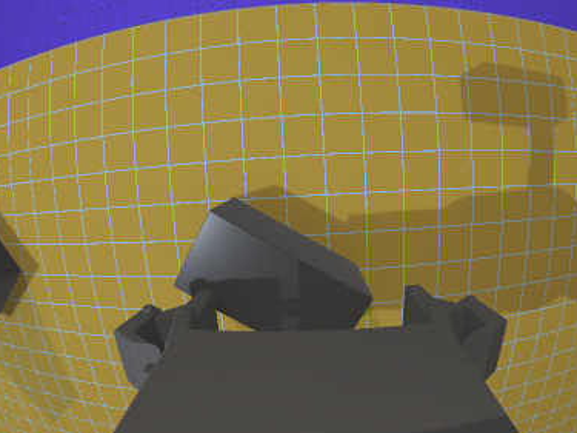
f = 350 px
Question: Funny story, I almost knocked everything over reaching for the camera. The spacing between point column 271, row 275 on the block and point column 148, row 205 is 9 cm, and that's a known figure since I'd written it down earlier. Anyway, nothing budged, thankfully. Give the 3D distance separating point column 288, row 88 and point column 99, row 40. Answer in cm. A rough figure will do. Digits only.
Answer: 12

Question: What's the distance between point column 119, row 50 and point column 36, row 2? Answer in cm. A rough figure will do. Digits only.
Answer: 112

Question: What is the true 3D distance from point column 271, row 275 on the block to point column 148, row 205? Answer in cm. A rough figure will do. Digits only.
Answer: 9

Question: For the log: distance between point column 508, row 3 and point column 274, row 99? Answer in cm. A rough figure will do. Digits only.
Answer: 101

